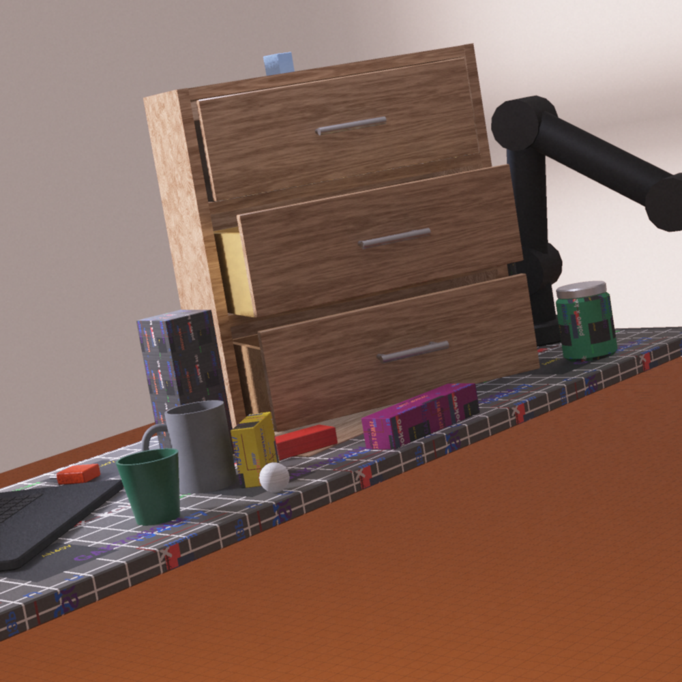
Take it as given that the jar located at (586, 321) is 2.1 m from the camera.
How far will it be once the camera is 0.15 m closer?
1.95 m
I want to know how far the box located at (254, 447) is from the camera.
1.7 m
